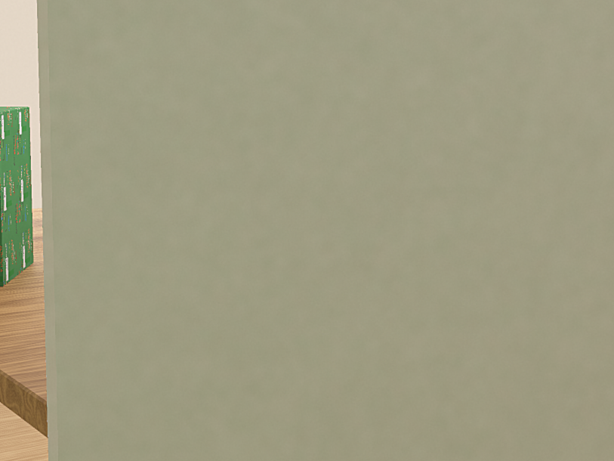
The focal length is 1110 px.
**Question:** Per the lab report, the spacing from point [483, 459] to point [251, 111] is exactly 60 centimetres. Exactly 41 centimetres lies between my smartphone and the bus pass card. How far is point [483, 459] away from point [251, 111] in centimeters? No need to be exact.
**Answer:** 60 centimetres

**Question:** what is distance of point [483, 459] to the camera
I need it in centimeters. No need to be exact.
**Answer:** 149 centimetres

